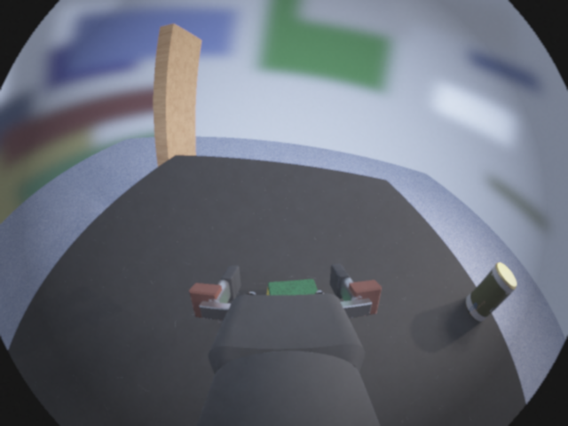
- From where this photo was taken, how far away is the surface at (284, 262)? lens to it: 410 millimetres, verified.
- 410 millimetres
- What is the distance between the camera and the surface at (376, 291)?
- Approximately 122 millimetres
